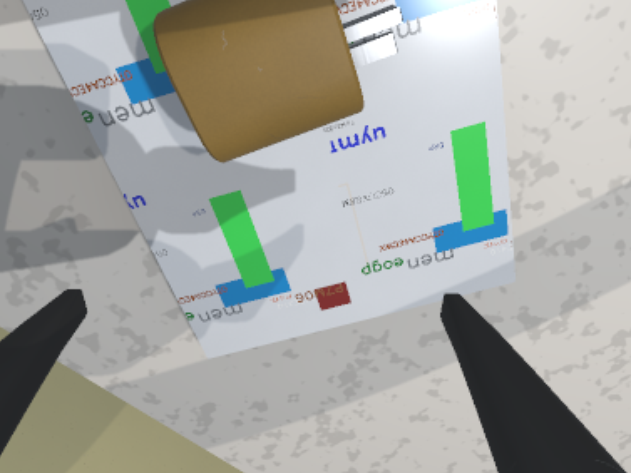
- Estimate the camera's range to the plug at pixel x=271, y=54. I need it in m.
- 0.123 metres.
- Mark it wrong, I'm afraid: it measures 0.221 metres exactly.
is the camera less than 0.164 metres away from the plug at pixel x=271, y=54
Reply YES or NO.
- NO.
